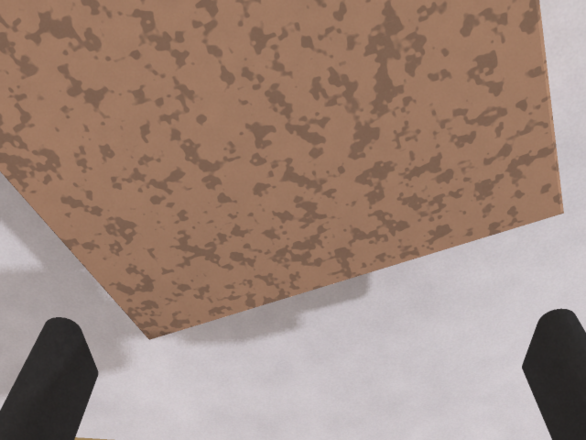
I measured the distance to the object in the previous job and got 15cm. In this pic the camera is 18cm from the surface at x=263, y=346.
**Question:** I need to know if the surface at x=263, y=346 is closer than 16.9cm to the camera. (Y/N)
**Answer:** N

